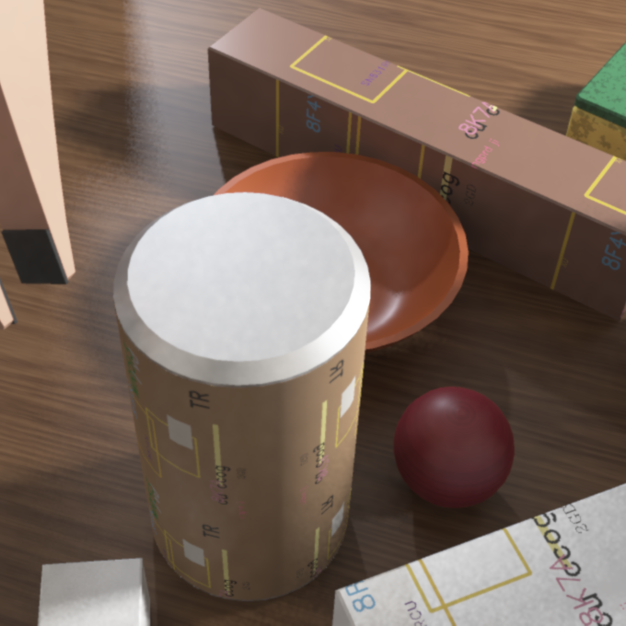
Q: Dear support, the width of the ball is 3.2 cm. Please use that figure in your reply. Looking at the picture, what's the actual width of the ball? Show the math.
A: True size ≈ 3.2 cm (from the question)
There's nothing to calculate: the width is 3.2 cm.
